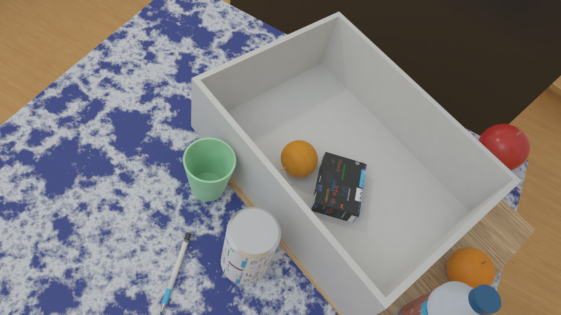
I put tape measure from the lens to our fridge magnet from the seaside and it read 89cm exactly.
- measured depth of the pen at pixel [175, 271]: 59.3cm
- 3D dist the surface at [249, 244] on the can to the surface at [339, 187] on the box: 21.6cm
